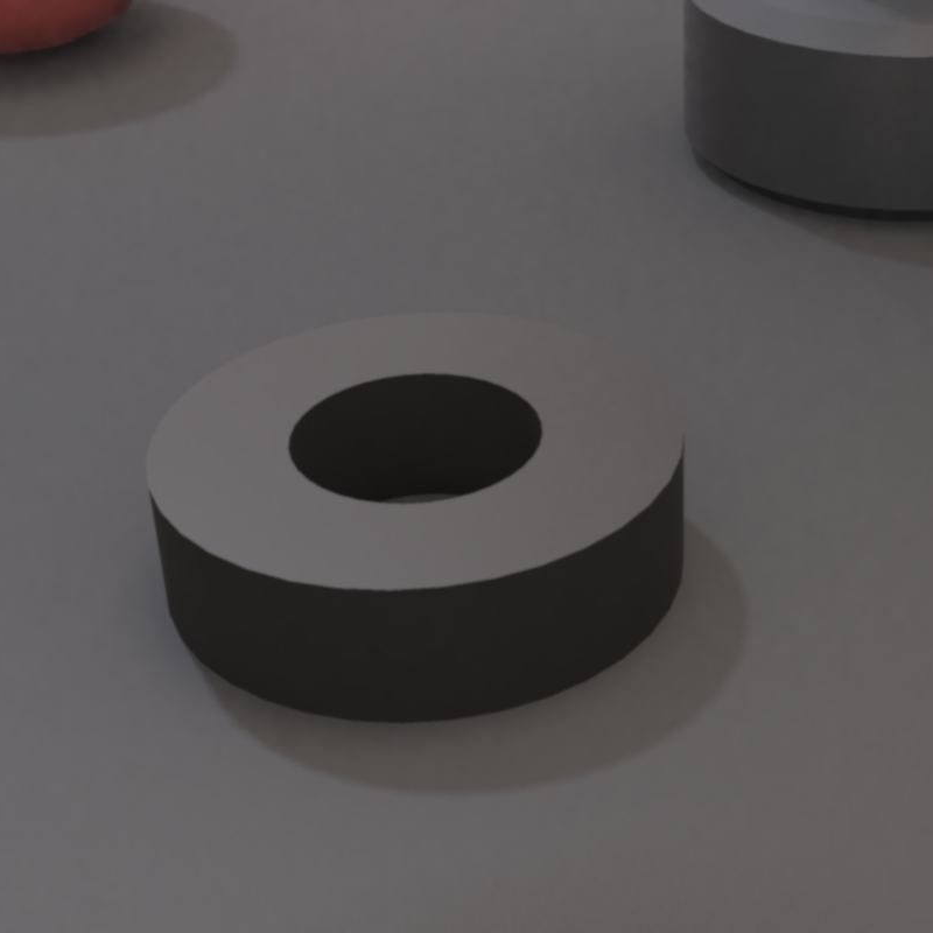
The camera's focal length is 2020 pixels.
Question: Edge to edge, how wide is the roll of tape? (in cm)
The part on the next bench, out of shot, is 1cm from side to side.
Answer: approx. 6.4 cm

